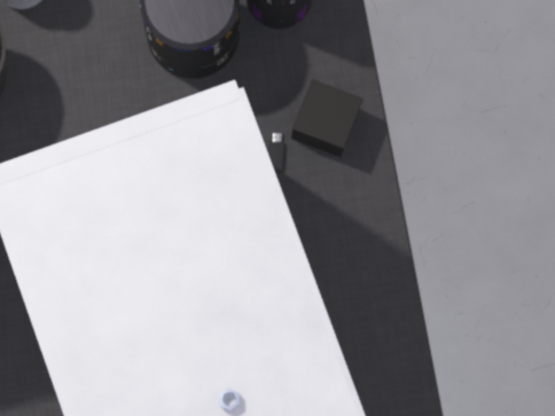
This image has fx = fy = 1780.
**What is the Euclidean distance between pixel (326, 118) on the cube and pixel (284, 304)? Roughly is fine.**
10 in

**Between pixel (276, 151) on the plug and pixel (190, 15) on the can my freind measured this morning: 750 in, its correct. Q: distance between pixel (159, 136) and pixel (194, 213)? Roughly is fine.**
2 in

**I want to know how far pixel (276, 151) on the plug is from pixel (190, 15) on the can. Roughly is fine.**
About 6 in, going by the photo. Is 750 in a typo?

